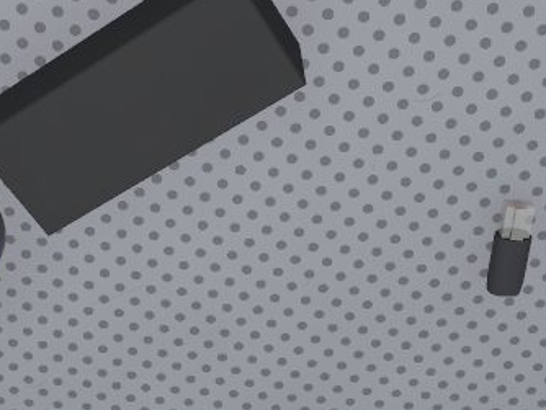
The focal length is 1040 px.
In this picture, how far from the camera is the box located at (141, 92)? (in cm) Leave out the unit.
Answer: 37.2
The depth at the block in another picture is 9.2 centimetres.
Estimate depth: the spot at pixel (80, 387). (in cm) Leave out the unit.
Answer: 48.9
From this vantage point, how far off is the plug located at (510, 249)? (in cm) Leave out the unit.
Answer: 44.7
